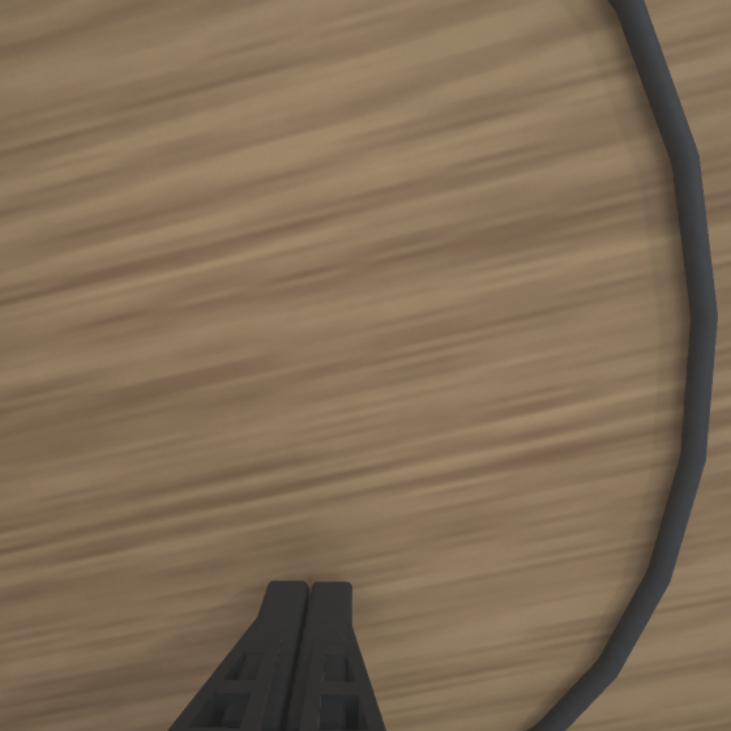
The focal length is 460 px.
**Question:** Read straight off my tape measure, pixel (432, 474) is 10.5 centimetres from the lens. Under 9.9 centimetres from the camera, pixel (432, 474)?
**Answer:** No

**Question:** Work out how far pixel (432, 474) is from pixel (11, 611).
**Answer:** 10.8 centimetres

